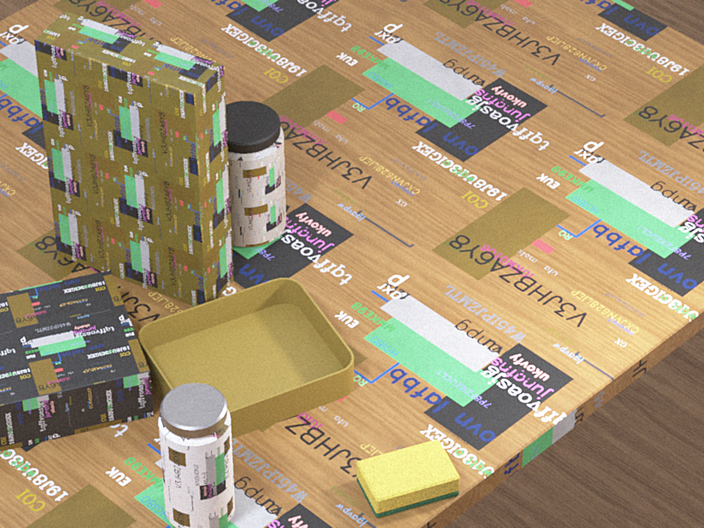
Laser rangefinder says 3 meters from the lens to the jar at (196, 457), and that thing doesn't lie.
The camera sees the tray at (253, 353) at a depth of 3.33 meters.
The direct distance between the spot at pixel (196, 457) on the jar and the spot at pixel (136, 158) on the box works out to 0.47 meters.
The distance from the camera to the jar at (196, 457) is 3 meters.
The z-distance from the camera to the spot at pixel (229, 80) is 3.77 meters.
